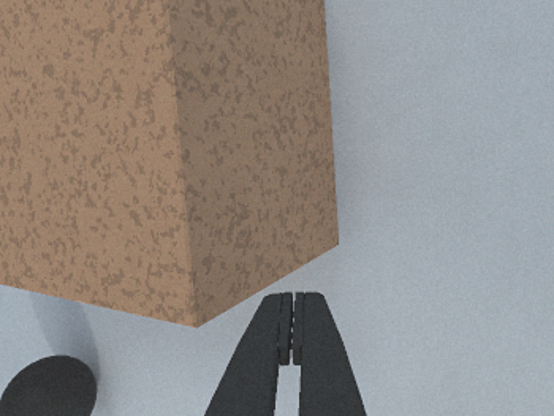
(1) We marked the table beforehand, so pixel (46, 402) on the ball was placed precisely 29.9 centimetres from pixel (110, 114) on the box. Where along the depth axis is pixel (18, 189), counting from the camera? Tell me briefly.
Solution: 22.2 centimetres from the camera.
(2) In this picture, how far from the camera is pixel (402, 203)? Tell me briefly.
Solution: 23.5 centimetres from the camera.
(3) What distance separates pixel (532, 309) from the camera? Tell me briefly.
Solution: 20.7 centimetres from the camera.
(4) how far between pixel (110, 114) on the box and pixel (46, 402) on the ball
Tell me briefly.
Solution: The stated value is 29.9 centimetres.
